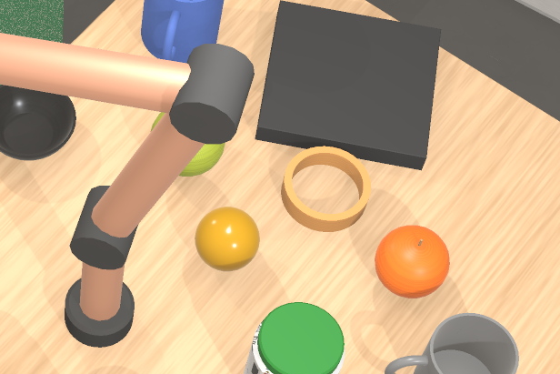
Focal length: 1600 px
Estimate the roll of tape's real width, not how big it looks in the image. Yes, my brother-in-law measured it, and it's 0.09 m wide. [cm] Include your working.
True size ≈ 9.0 cm (from the question)
No estimate is needed, so the answer is 9.0 cm.
